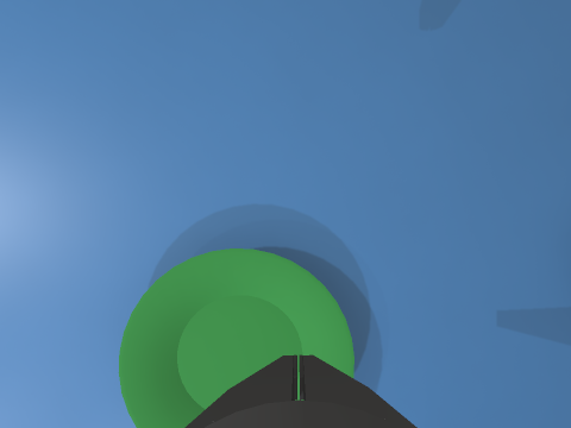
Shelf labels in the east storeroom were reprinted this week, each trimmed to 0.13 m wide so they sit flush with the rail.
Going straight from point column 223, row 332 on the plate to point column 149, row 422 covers 0.073 m.
